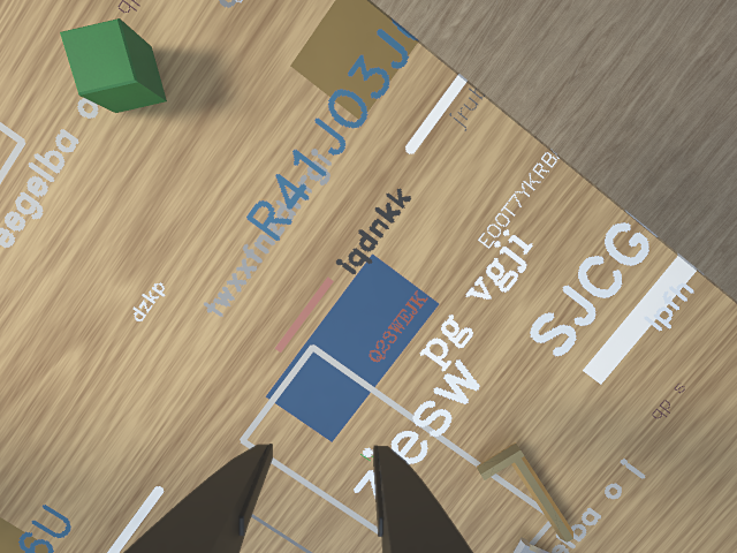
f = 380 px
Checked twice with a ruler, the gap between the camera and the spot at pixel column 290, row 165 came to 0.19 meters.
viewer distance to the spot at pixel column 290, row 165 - 0.19 meters
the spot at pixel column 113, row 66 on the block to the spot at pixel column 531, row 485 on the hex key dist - 0.287 meters
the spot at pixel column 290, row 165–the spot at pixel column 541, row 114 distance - 1.022 meters
